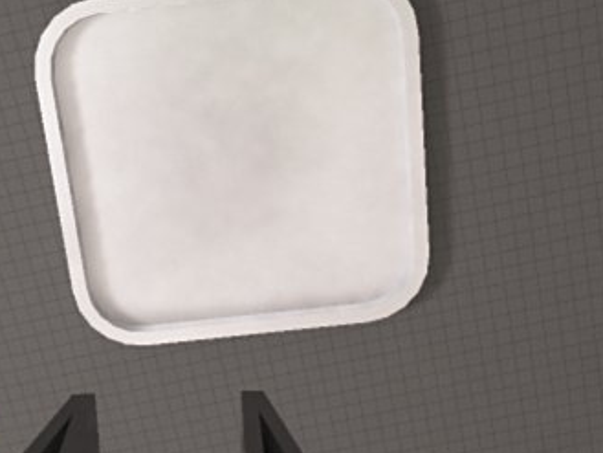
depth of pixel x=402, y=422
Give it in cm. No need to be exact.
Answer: 45cm
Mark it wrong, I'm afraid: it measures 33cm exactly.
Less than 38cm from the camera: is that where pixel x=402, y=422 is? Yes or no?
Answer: yes
